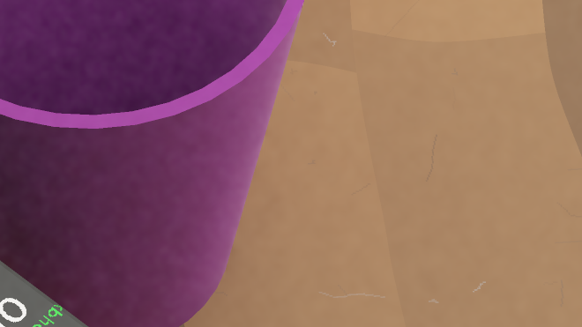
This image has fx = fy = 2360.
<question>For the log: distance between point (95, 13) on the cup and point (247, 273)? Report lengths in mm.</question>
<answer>around 68mm</answer>
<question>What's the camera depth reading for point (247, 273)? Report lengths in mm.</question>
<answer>around 531mm</answer>
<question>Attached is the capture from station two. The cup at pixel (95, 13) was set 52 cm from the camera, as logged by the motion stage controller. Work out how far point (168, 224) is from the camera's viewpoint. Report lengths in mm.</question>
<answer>around 472mm</answer>
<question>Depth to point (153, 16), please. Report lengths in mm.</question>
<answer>around 518mm</answer>
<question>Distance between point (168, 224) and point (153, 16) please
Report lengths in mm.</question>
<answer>around 64mm</answer>
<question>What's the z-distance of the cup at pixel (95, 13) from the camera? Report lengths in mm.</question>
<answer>520mm</answer>
